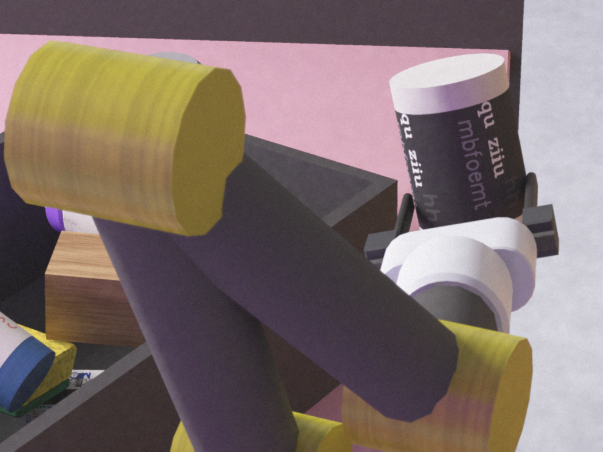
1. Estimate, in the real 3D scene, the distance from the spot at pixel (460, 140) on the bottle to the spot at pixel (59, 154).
The 3D distance between the spot at pixel (460, 140) on the bottle and the spot at pixel (59, 154) comes to 438 millimetres.
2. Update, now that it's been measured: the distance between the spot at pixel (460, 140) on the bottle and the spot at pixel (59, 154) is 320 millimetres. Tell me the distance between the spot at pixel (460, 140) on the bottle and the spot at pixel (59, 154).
From the spot at pixel (460, 140) on the bottle to the spot at pixel (59, 154) it is 320 millimetres.
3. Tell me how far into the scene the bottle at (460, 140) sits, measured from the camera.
The bottle at (460, 140) has a depth from the camera of 790 millimetres.
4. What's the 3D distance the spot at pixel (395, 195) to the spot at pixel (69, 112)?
Straight-line distance, the spot at pixel (395, 195) to the spot at pixel (69, 112): 440 millimetres.
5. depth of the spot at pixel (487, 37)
The distance from the camera to the spot at pixel (487, 37) is 1263 millimetres.
